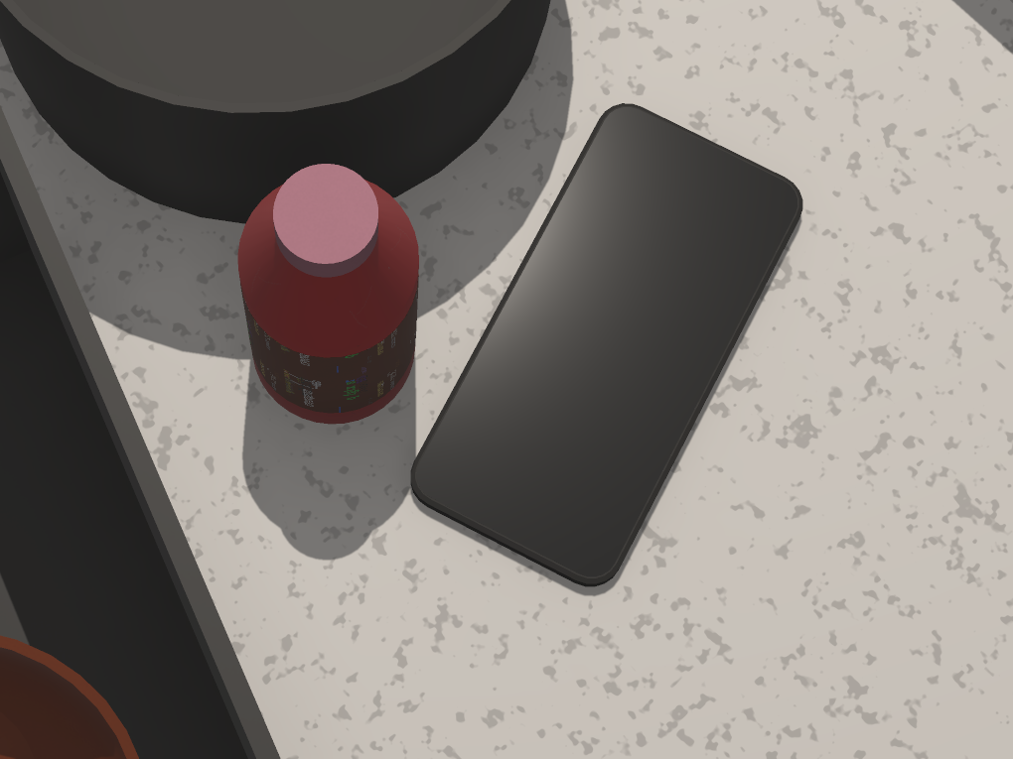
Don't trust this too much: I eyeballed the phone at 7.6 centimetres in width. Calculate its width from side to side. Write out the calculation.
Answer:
Depth ≈ 92.1 cm
Endpoints: (506, 291), (708, 395)
Span in pixels = sqrt((708 - 506)^2 + (395 - 291)^2) = 227 px
Focal length ≈ 2800 px
True span = depth * span in pixels / focal length = 92.1 * 227 / 2800 = 7.5 cm
